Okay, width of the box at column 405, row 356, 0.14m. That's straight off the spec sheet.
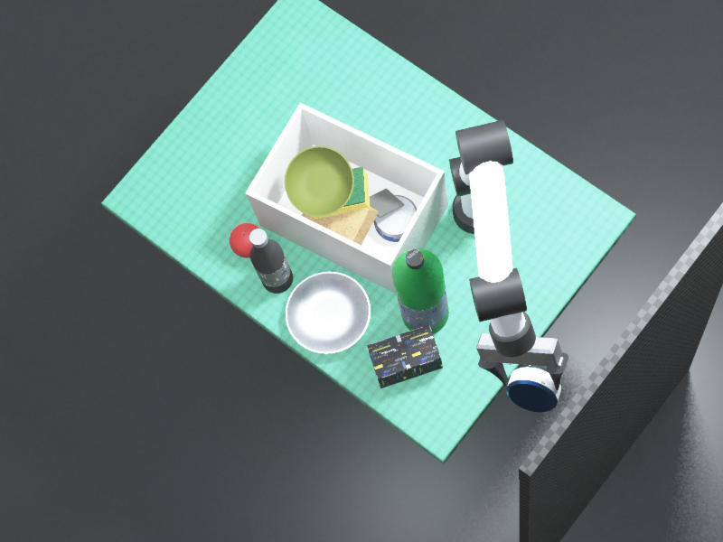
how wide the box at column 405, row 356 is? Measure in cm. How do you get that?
True size ≈ 14.0 cm, as given
Answer: 14.0 cm
